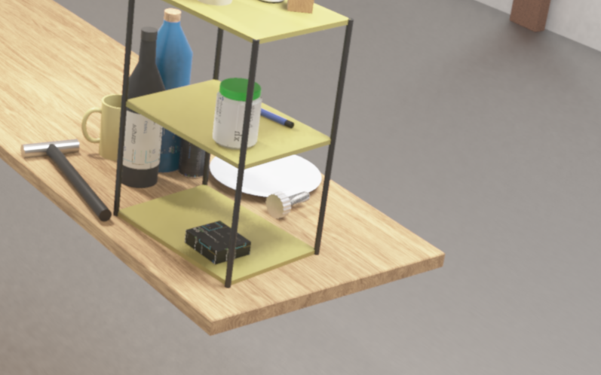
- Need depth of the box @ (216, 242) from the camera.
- 7.8 feet
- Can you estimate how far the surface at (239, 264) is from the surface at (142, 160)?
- 1.1 feet
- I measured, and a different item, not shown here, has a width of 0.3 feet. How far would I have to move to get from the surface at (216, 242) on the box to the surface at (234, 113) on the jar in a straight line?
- 0.8 feet
